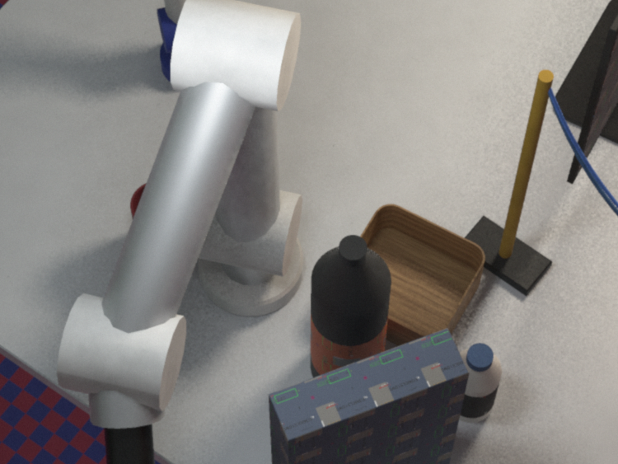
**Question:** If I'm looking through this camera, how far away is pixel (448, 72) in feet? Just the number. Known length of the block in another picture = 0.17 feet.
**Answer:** 7.4

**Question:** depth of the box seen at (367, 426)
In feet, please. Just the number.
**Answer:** 5.7

